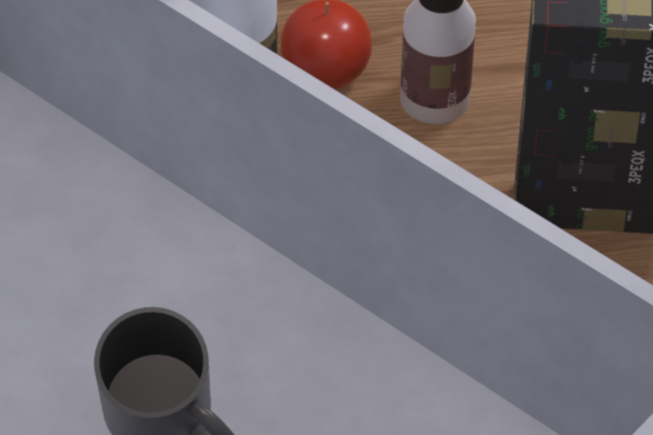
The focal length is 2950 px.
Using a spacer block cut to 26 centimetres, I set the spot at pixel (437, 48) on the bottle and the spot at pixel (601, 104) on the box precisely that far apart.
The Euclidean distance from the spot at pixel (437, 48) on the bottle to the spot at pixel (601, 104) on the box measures 26 centimetres.
